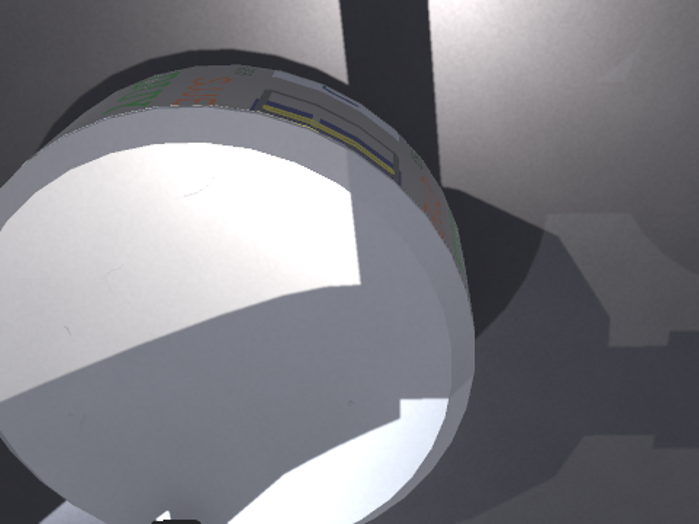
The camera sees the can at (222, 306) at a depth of 13.5 cm.
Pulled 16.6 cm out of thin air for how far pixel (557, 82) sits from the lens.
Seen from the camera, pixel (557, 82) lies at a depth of 15.1 cm.
